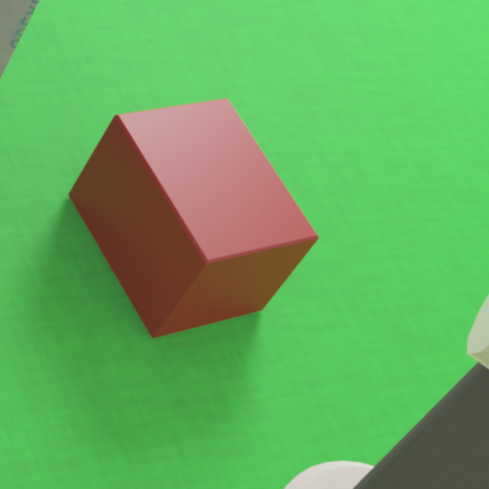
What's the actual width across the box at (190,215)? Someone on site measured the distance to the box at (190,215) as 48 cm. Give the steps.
Distance = 48.0 cm (your figure)
Opposite edges: (106, 260), (270, 164)
Apparent size = sqrt((270 - 106)**2 + (260 - 164)**2) = 190 px
Focal length ~ 1600 px
Actual size = distance * apparent size / focal length = 48.0 * 190 / 1600 = 5.7 cm
